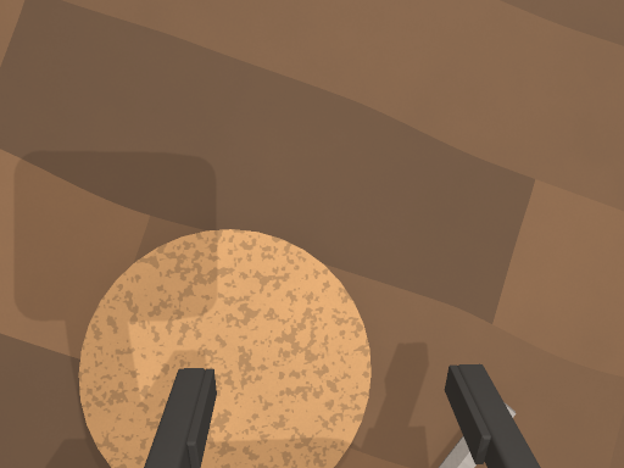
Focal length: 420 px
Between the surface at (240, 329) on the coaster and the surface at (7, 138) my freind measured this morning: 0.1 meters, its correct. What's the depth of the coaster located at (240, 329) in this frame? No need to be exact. ~0.14 meters
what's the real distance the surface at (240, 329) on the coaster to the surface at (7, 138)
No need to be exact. 0.1 meters
